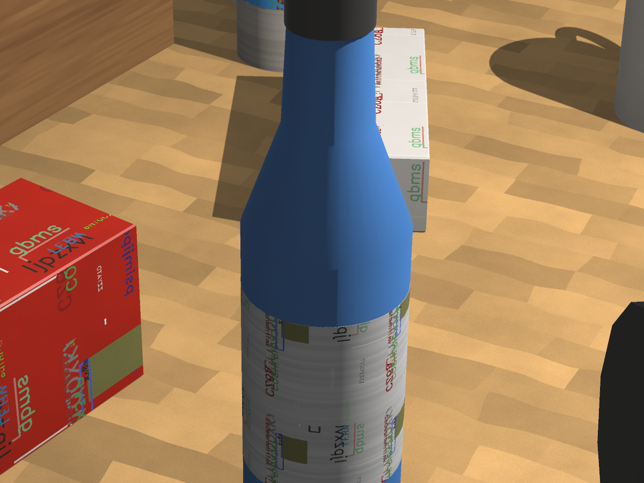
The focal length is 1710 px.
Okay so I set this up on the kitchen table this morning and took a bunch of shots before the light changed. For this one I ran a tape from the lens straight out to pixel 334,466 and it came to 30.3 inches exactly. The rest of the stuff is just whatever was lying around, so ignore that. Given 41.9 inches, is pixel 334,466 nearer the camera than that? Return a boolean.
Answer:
True
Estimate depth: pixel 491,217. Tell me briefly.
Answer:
That's 43.3 inches.
